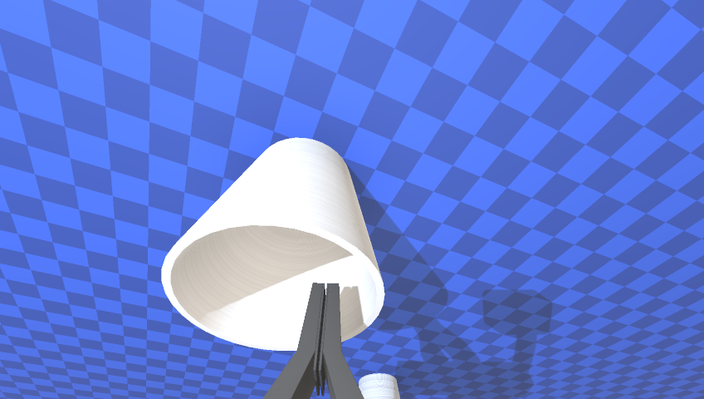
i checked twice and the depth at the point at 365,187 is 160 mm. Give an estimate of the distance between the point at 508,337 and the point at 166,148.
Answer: 306 mm.
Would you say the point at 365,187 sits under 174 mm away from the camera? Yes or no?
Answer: Yes.
